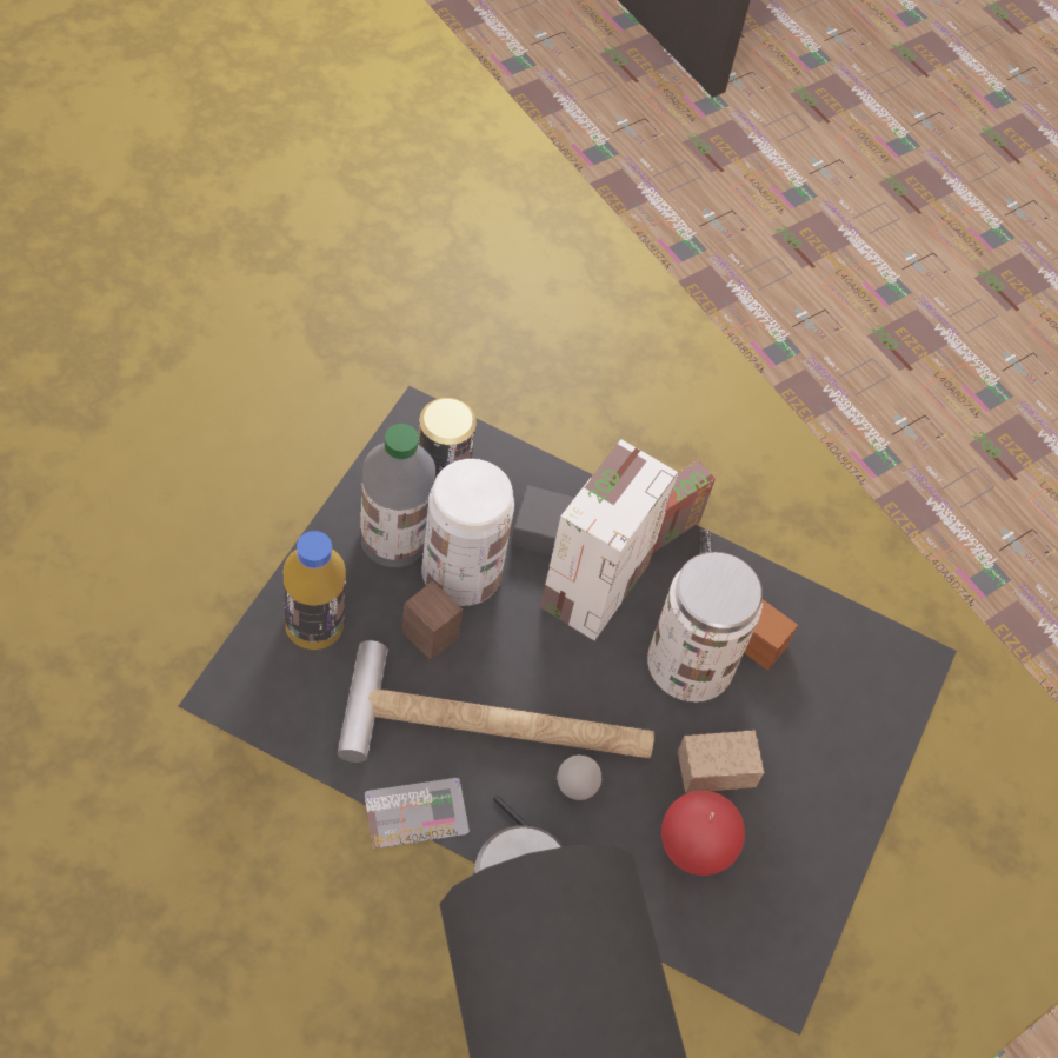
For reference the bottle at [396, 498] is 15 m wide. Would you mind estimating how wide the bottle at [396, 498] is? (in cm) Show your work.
15 m can't be right, so I'll go by the picture.
Distance ≈ 153.6 cm
Endpoints: (361, 493), (428, 497)
Size in the image = sqrt((428 - 361)^2 + (497 - 493)^2) = 67 px
Focal length ≈ 1670 px
True size = distance * size in the image / focal length = 153.6 * 67 / 1670 = 6.2 cm
